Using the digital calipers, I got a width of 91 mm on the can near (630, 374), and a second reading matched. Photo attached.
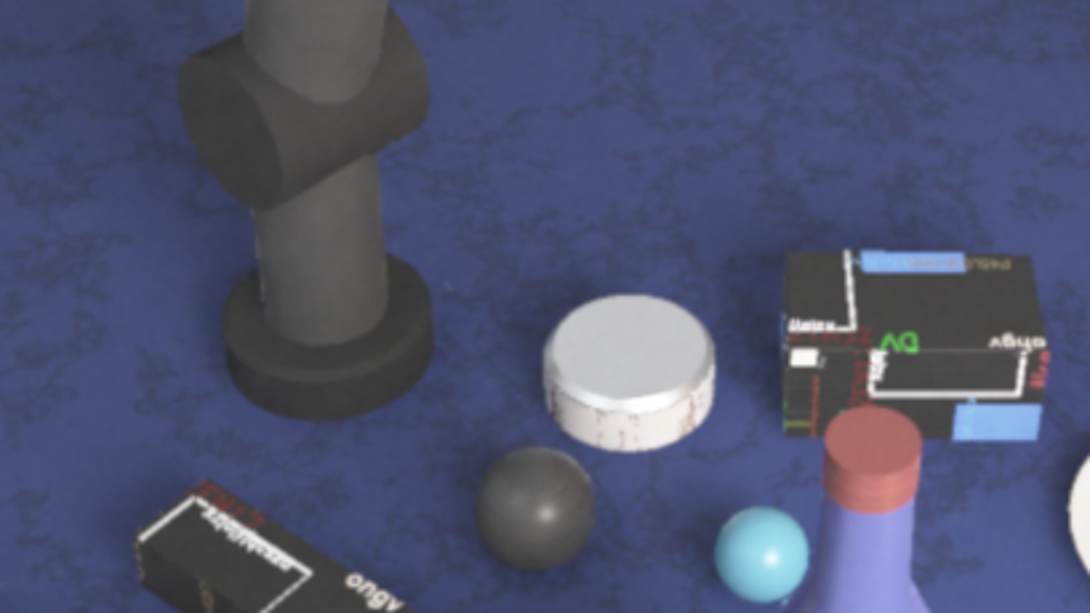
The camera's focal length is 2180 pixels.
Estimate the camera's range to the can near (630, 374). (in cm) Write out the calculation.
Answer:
True size = 9.1 cm (your figure)
Endpoints: (547, 373), (712, 373)
Size in pixels = 712 − 547 = 165 px
Distance = focal length × true size ÷ size in pixels = 2180 × 9.1 ÷ 165 = 120.2 cm
